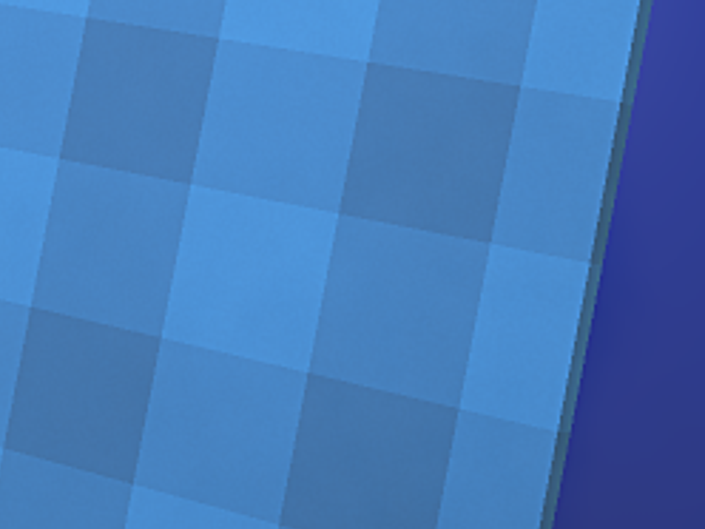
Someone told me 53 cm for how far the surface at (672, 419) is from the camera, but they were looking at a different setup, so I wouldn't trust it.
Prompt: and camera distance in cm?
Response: 80.7 cm.

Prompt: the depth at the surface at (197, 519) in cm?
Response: 15.8 cm.

